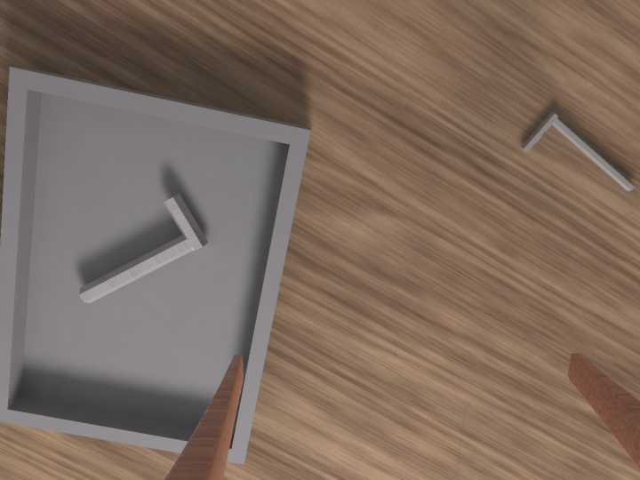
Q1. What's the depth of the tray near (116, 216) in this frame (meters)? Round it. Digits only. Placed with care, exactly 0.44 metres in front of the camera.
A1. 0.44

